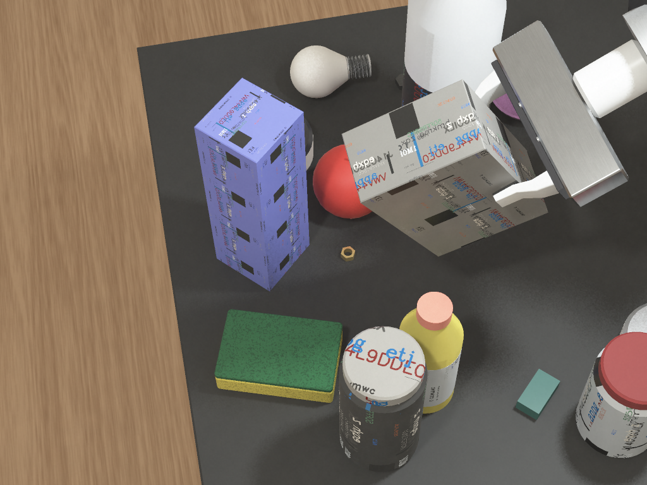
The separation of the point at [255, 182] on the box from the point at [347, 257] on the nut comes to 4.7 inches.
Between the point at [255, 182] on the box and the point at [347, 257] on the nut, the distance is 4.7 inches.
